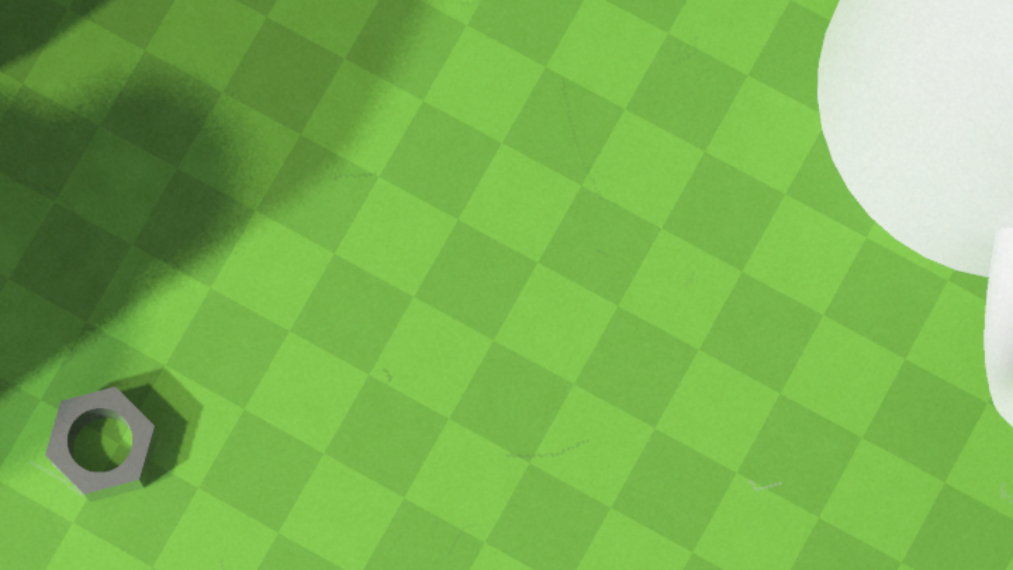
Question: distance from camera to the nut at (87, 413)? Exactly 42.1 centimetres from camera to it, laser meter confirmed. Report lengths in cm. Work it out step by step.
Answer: Distance ≈ 42.1 cm (from the question)
So the depth is 42.1 cm.
